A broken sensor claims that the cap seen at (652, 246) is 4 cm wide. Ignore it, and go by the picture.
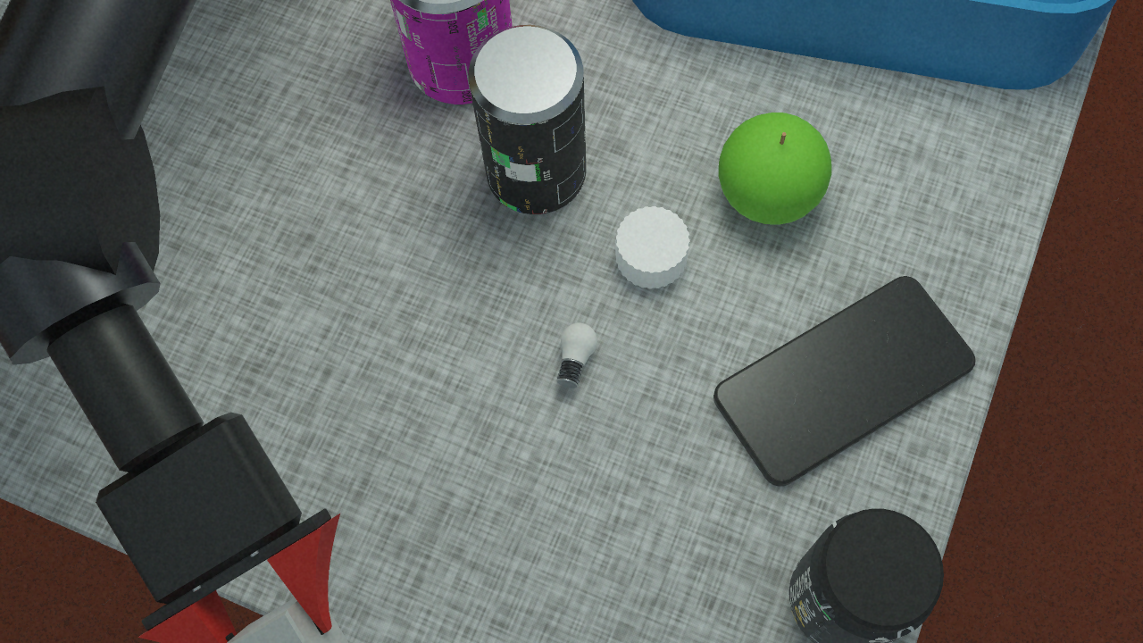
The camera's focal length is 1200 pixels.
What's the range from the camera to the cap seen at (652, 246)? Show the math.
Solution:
Actual size ≈ 4.4 cm
Edge pixels: (616, 245), (688, 249)
Apparent size = √((688 − 616)² + (249 − 245)²) = 72 px
Depth = focal length × actual size ÷ apparent size = 1200 × 4.4 ÷ 72 = 73.3 cm
